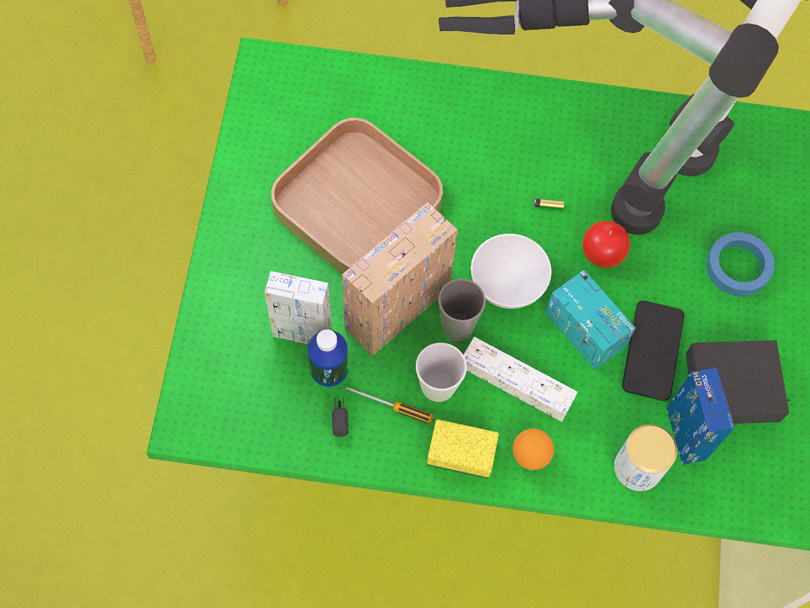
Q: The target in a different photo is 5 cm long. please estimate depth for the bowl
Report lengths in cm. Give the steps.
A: Real span ≈ 11.6 cm
Opposite edges: (482, 290), (542, 249)
Span in pixels = √((542 − 482)² + (290 − 249)²) = 73 px
Focal length ≈ 1240 px
Distance = focal length × real span ÷ span in pixels = 1240 × 11.6 ÷ 73 = 197.0 cm
